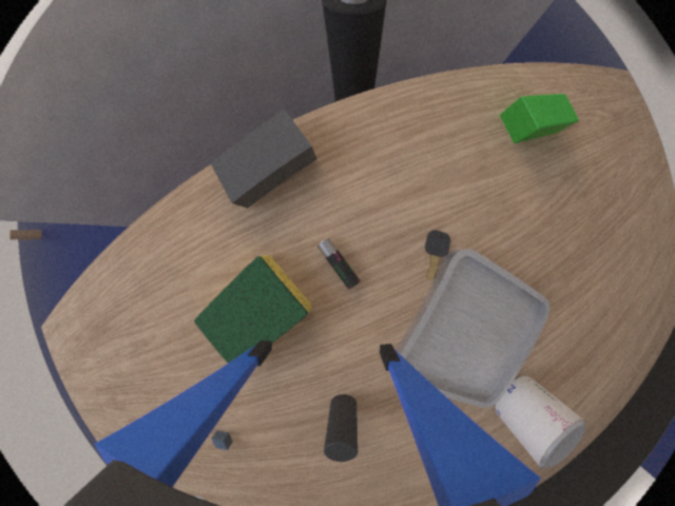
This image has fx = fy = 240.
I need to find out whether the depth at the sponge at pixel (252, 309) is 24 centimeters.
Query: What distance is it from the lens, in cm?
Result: It's roughly 20.9 centimeters from the lens.
